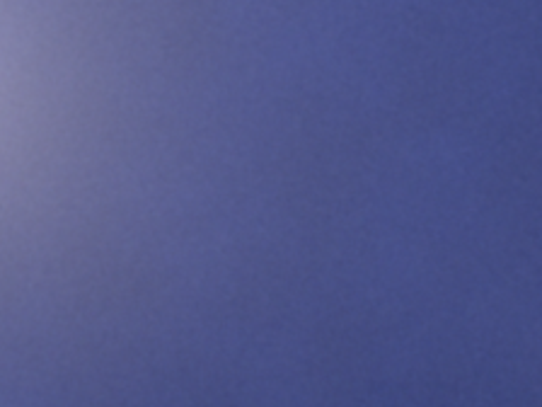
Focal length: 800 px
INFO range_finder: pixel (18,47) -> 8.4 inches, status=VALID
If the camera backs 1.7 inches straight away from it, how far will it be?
10.1 inches
